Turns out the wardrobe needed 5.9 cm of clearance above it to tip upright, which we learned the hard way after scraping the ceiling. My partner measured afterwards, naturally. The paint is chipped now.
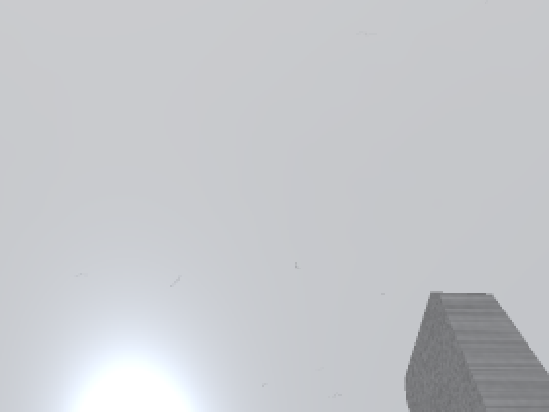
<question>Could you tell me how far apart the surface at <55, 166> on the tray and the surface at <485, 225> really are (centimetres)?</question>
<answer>6 cm</answer>
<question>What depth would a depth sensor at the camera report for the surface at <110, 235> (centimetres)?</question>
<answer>14.7 cm</answer>
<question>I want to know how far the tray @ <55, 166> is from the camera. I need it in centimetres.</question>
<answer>13.9 cm</answer>
